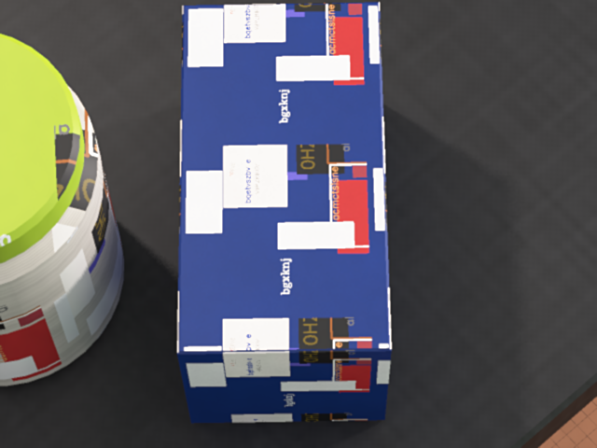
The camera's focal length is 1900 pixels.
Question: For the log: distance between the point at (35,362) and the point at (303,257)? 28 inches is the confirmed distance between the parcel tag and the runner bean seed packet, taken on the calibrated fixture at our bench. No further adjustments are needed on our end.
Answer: 4 inches

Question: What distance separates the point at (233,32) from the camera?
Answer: 26 inches

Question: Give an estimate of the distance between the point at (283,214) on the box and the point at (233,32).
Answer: 3 inches

